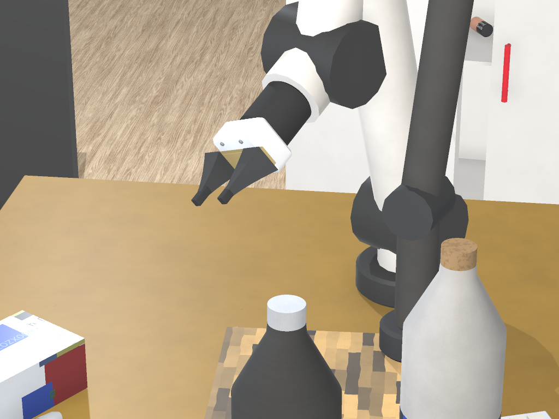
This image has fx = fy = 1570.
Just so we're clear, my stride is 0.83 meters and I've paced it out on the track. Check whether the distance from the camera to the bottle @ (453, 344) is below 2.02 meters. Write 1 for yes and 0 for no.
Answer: 1
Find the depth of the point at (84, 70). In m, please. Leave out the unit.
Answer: 4.52
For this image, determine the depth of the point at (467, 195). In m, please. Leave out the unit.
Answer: 3.02
